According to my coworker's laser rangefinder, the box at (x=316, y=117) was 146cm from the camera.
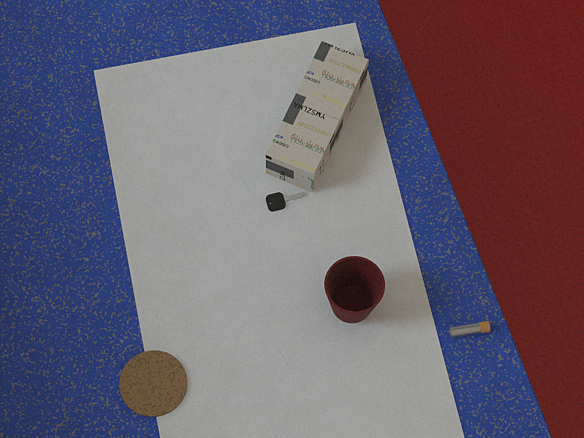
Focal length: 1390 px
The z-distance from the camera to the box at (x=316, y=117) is 146cm.
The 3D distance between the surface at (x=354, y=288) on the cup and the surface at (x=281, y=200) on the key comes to 12cm.
